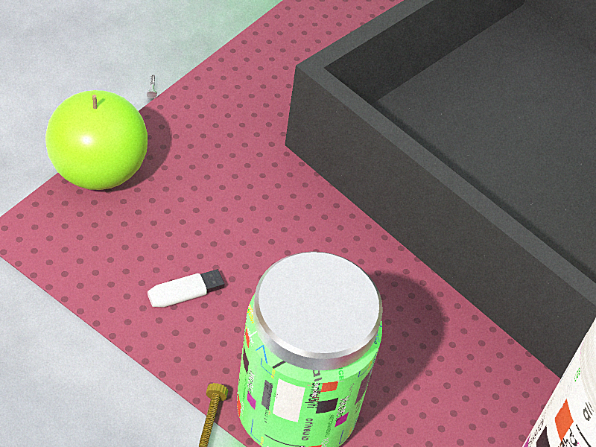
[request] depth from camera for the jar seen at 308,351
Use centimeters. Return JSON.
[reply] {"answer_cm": 52.9}
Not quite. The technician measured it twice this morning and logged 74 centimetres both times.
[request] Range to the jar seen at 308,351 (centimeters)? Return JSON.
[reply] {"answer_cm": 74}
